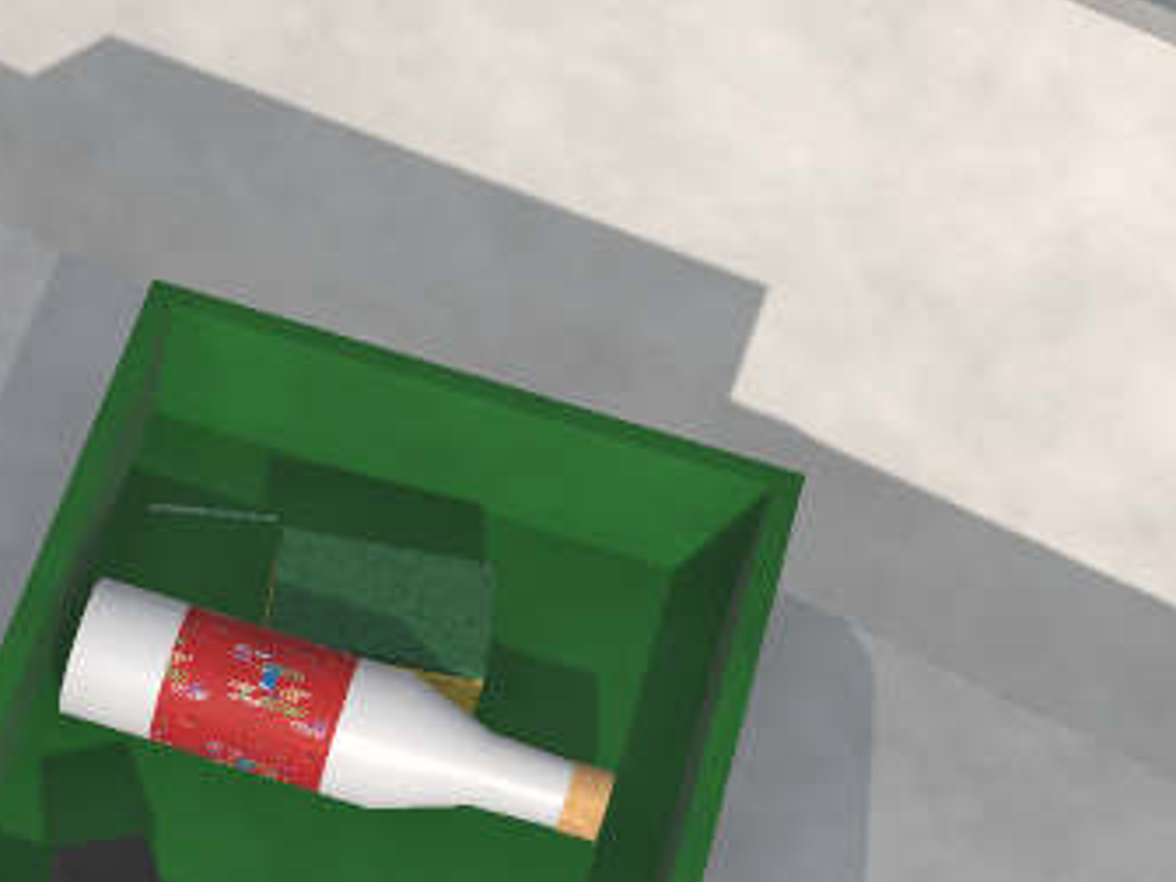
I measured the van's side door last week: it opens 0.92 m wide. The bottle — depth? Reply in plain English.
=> The camera is 1.62 m from the bottle.
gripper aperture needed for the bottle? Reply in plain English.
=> 0.06 m or so.
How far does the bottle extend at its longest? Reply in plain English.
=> That's around 0.23 m.
